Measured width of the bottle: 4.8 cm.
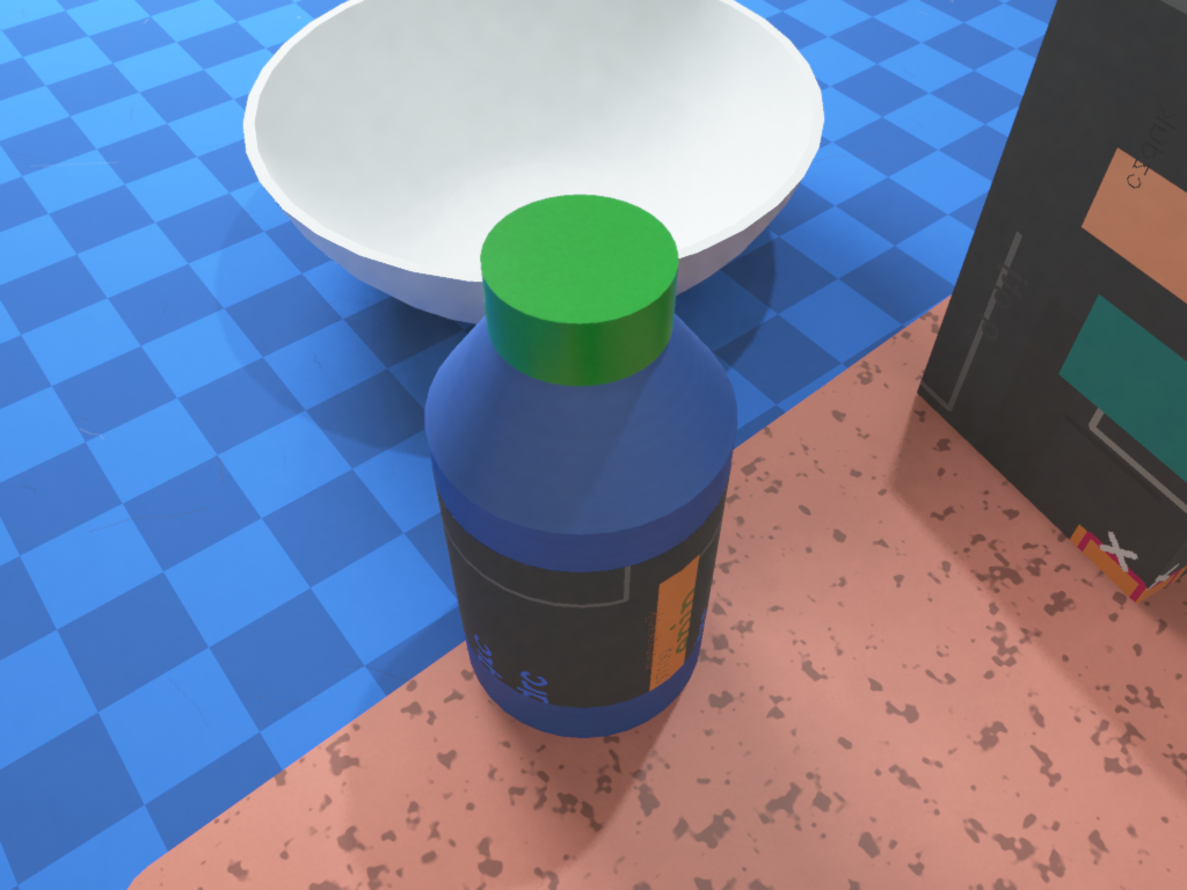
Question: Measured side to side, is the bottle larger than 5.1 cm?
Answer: nope

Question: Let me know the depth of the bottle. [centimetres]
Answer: 14.8 cm

